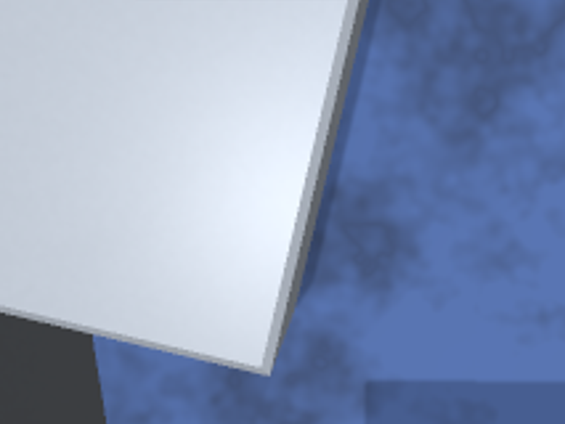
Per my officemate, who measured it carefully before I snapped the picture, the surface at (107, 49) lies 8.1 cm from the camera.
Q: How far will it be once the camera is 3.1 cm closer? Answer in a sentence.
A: It works out to 5 cm.
